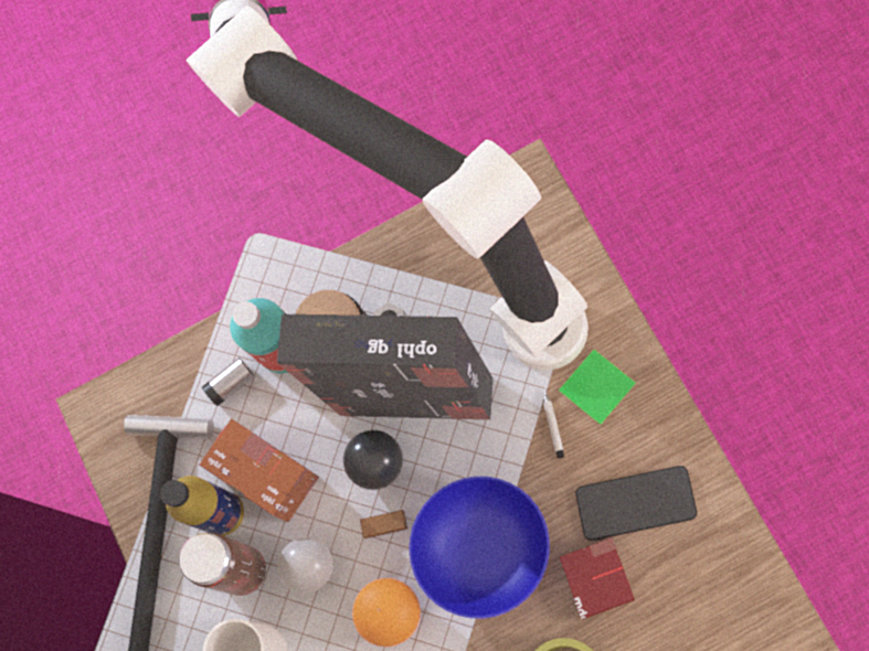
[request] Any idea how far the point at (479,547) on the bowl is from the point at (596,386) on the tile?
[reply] 0.25 m.
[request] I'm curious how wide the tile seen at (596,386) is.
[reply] 0.07 m.
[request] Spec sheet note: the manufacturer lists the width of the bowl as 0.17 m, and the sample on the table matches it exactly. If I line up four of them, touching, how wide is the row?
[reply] 0.68 m.
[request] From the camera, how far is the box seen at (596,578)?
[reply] 1.67 m.
